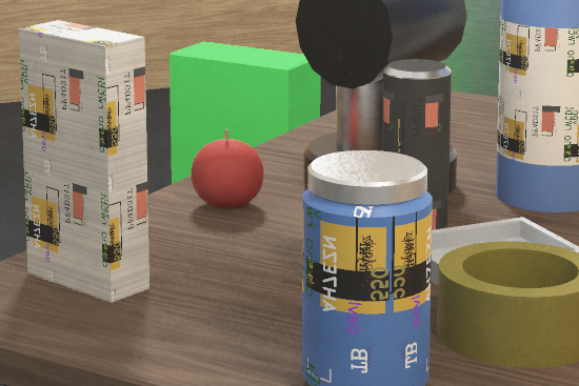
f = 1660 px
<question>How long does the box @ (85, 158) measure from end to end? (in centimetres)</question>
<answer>19.4</answer>
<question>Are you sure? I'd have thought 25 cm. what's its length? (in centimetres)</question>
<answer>19.4</answer>
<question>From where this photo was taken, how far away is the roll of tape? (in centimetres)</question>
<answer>105.3</answer>
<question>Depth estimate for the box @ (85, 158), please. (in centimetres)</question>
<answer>117.3</answer>
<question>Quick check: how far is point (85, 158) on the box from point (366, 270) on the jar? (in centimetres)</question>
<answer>26.5</answer>
